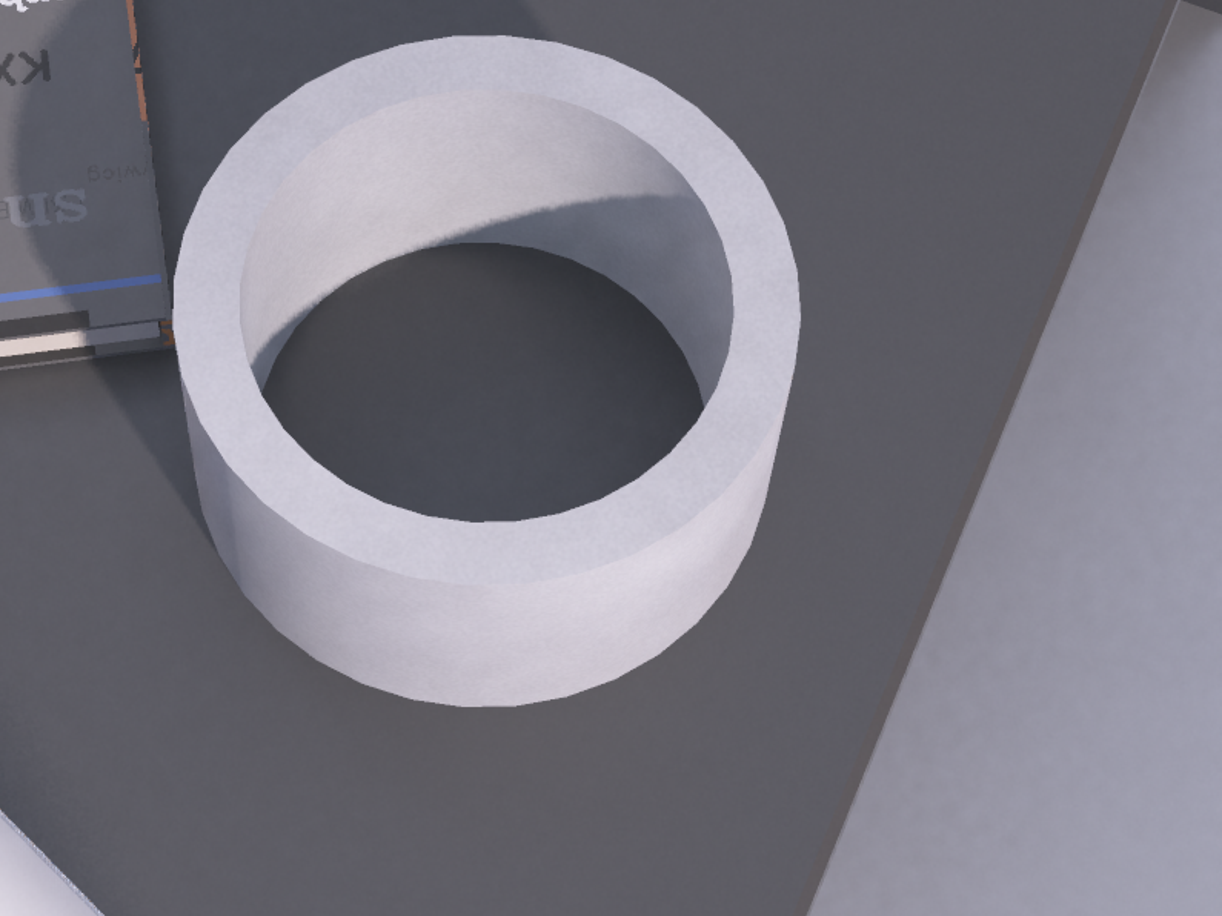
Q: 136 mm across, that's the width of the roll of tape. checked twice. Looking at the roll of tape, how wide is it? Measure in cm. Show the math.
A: Real size: about 13.6 cm (your figure)
There's nothing to calculate: the width is 13.6 cm.
